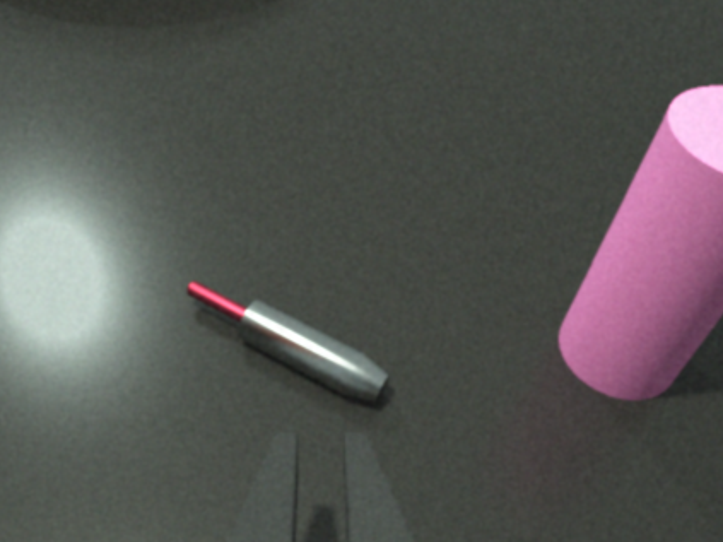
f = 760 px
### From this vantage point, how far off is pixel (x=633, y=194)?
15.5 cm

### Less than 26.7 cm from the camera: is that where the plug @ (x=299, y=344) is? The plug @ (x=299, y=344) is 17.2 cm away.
Yes

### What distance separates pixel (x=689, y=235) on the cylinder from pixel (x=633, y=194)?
1.5 cm

